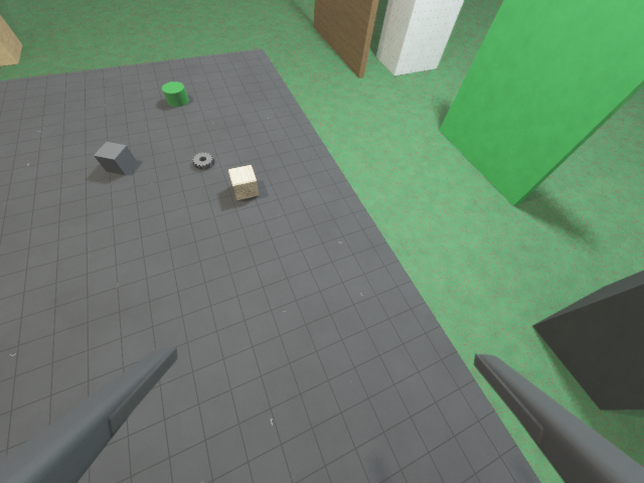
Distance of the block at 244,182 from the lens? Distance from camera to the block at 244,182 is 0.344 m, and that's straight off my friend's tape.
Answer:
I'll go with the given 0.344 m.
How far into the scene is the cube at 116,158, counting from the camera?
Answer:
Depth: 0.353 m.
